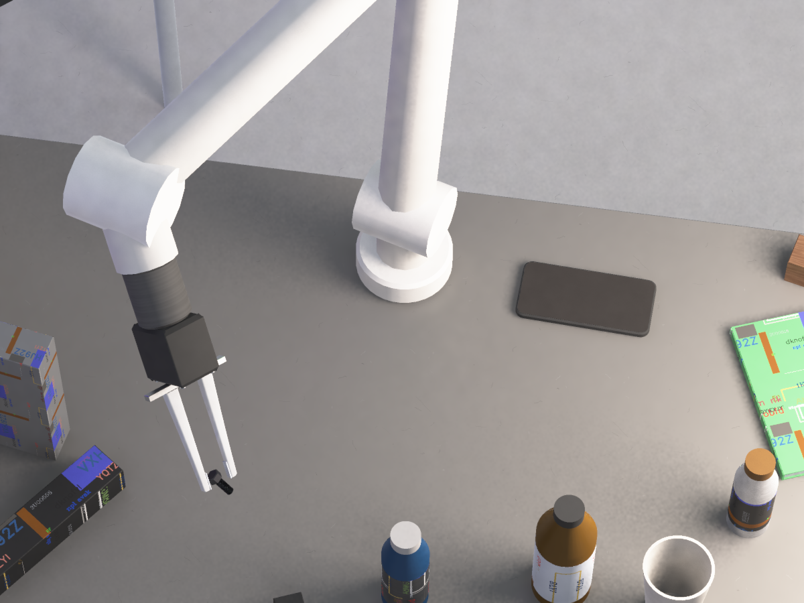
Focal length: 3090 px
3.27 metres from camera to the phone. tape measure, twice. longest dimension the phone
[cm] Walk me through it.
Distance from the camera: about 327.0 cm (given)
Edge pixels: (519, 288), (653, 310)
Span in pixels = sqrt((653 - 519)^2 + (310 - 288)^2) = 136 px
Real span = distance from the camera * span in pixels / focal length = 327.0 * 136 / 3090 = 14.4 cm
